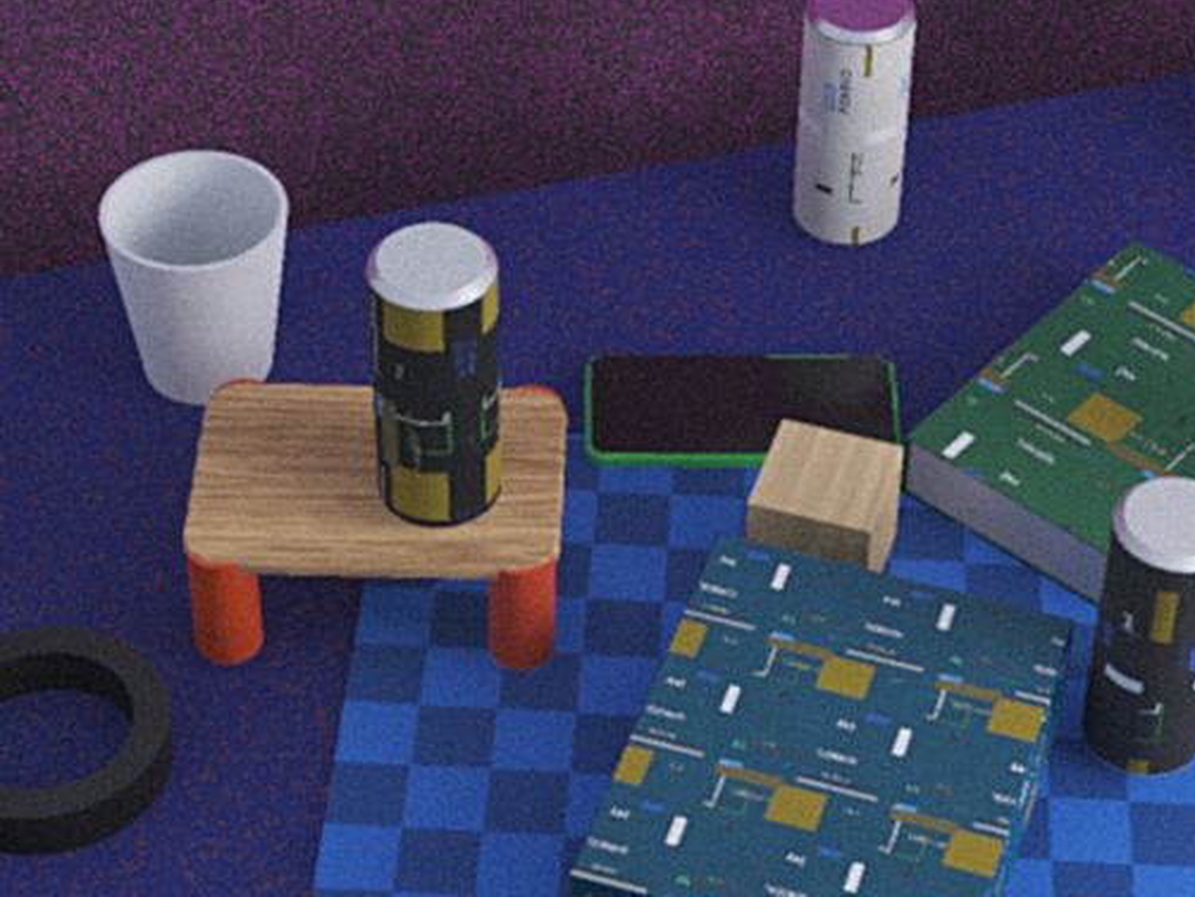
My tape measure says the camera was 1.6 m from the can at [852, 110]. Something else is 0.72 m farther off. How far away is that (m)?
2.32 m.
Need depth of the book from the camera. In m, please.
1.52 m.
